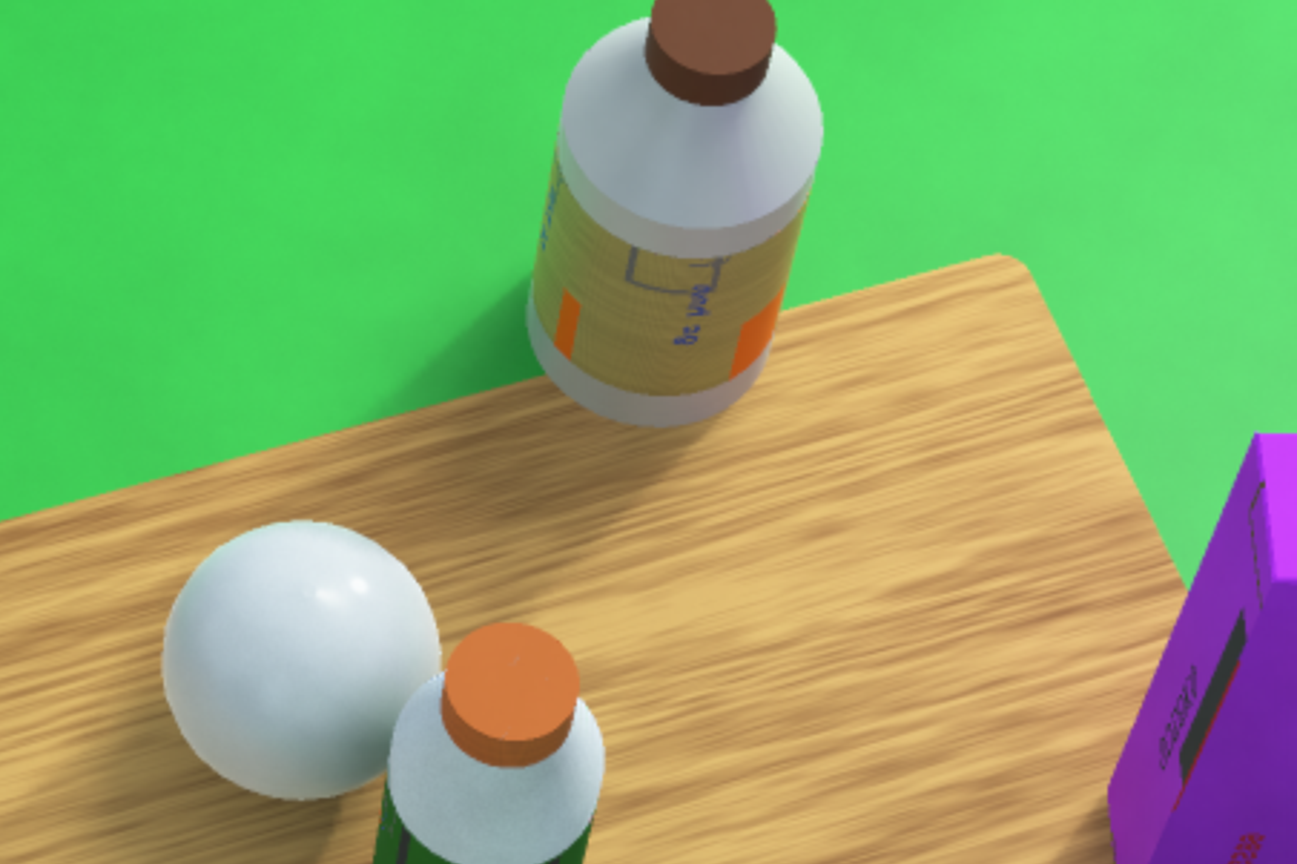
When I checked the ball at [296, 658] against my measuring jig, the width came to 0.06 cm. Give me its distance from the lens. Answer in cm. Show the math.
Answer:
0.06 cm can't be right, so I'll go by the picture.
True size ≈ 6.0 cm
Endpoints: (178, 595), (401, 713)
Size in the image = sqrt((401 - 178)^2 + (713 - 595)^2) = 252 px
Focal length ≈ 5160 px
Depth = focal length * true size / size in the image = 5160 * 6.0 / 252 = 122.9 cm
